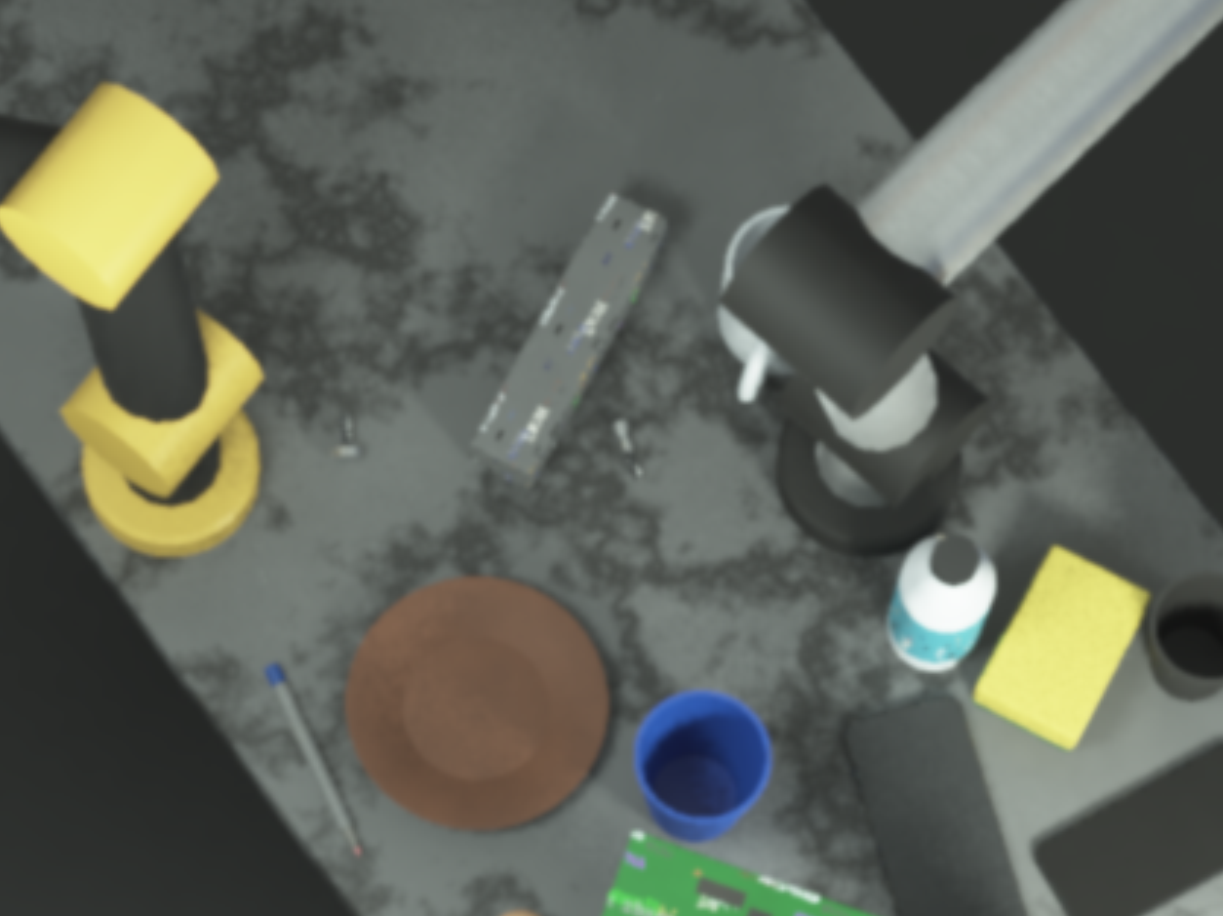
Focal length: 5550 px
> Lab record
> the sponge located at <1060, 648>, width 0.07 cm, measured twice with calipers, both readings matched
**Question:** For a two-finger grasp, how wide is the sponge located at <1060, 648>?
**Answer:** 0.07 cm can't be right. It looks like about 0.07 metres.

